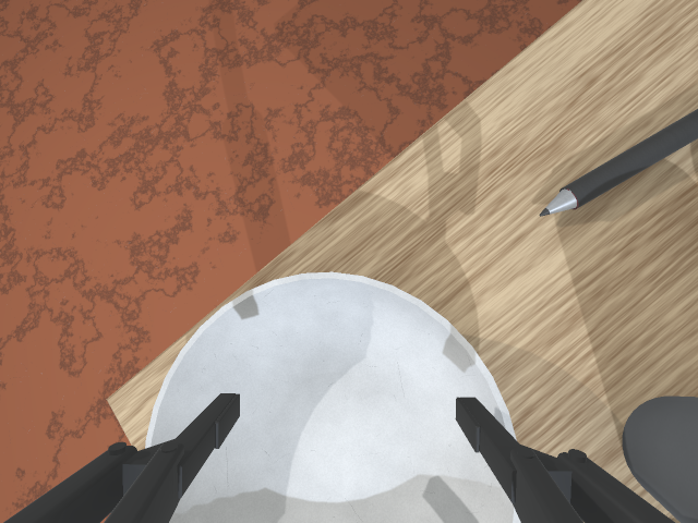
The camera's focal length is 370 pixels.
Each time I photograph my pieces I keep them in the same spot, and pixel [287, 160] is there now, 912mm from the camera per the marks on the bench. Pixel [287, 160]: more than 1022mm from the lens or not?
No.
